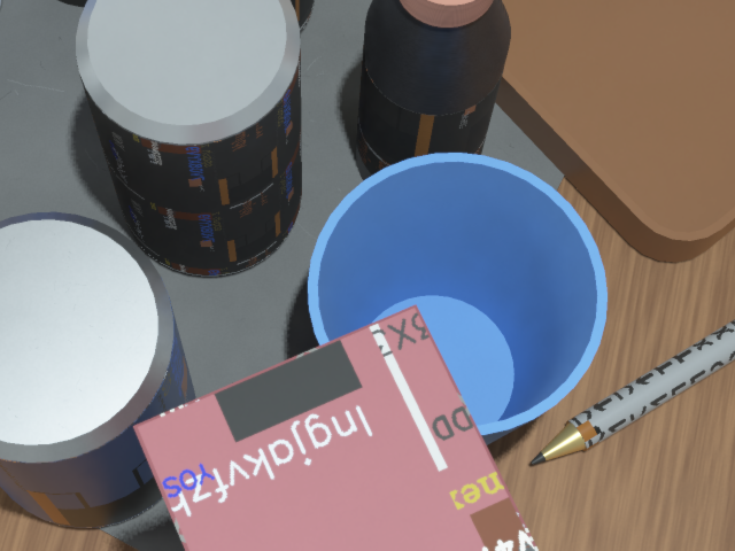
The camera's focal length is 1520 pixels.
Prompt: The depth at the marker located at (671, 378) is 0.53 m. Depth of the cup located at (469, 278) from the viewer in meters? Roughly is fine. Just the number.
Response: 0.53

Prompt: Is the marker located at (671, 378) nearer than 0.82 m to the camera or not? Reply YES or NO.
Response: YES

